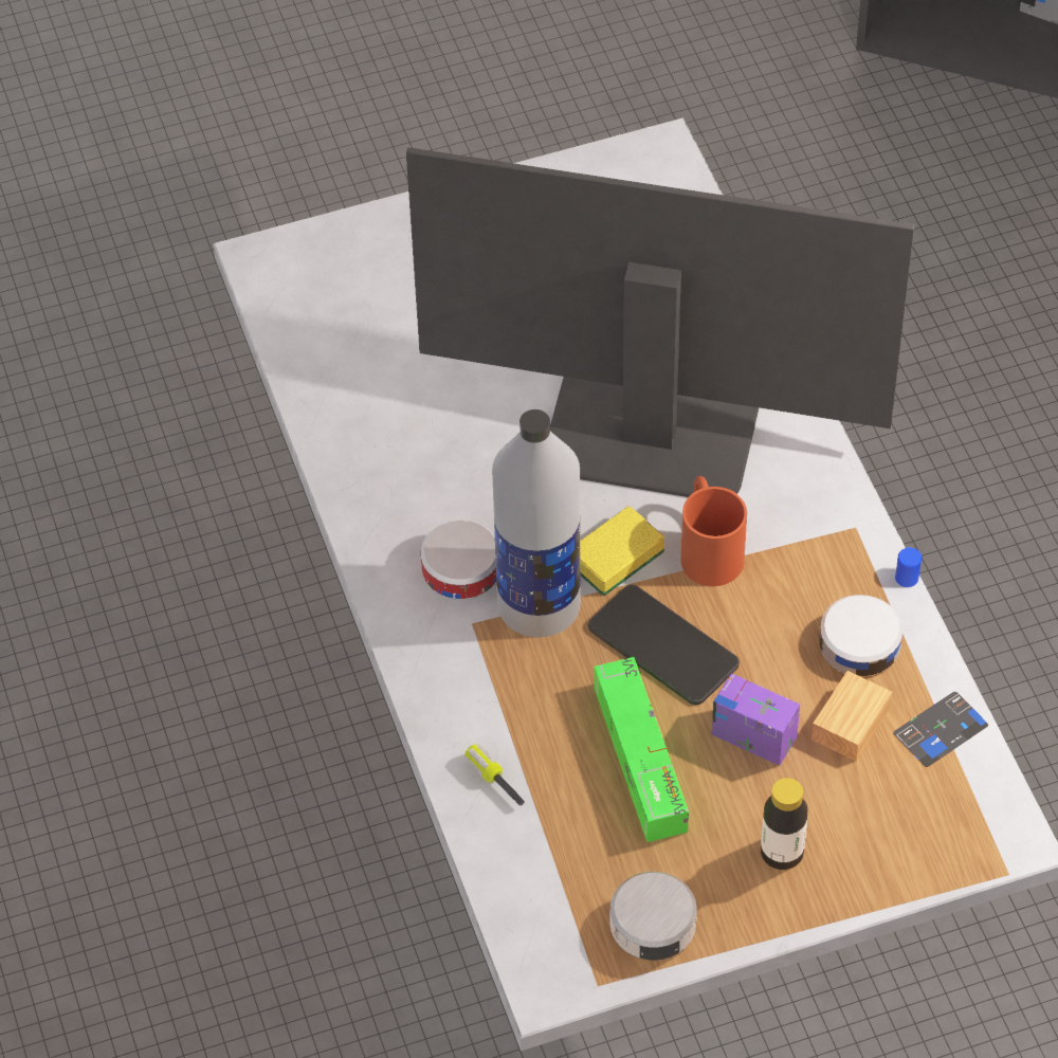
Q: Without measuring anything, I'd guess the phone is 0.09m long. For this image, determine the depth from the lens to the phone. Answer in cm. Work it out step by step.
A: Real size: about 15.4 cm
Opposite edges: (607, 604), (721, 685)
Apparent size = sqrt((721 - 607)^2 + (685 - 604)^2) = 140 px
Focal length: about 3290 px
Distance from the camera = focal length * real size / apparent size = 3290 * 15.4 / 140 = 361.9 cm
